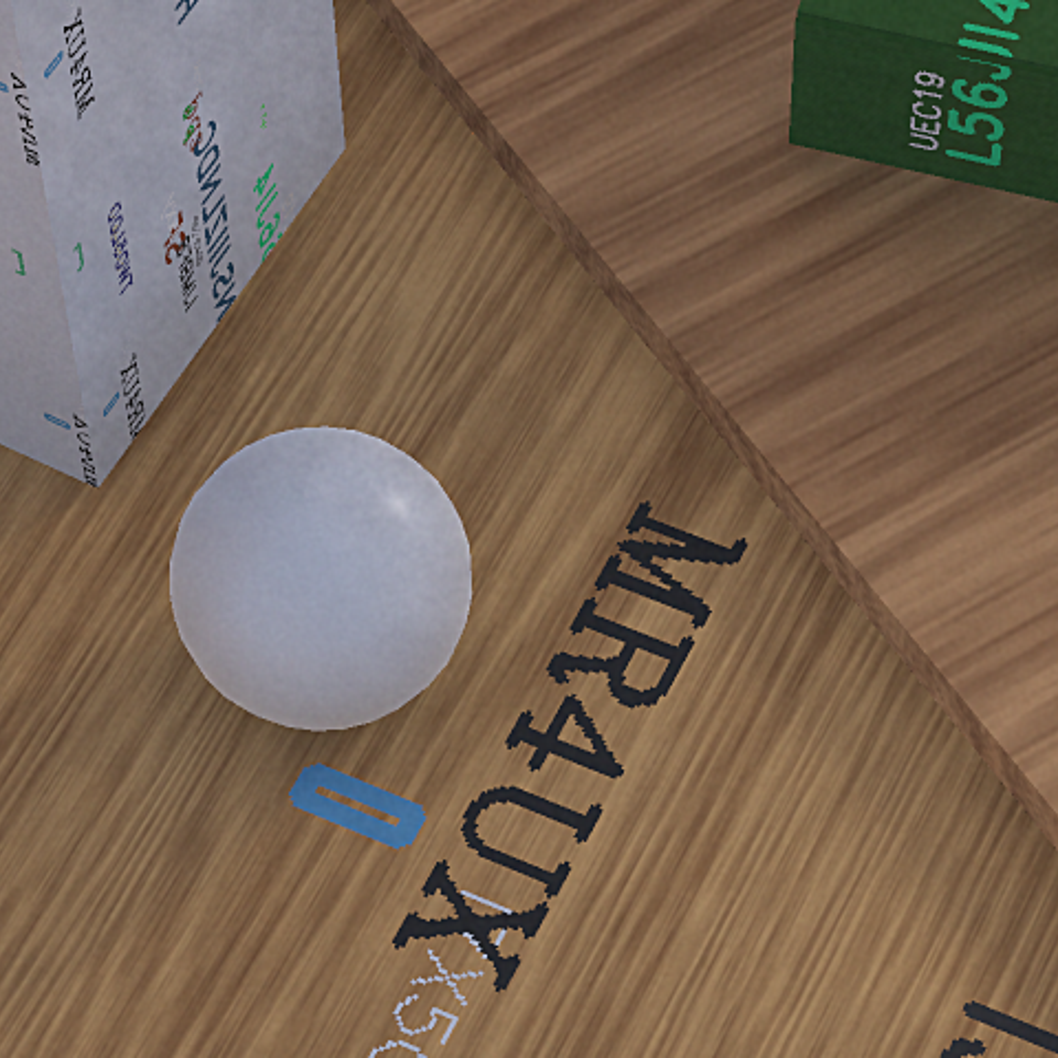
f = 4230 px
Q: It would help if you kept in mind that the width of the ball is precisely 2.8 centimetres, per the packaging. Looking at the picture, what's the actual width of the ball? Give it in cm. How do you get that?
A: Physical size = 2.8 cm (from the question)
No estimate is needed, so the answer is 2.8 cm.
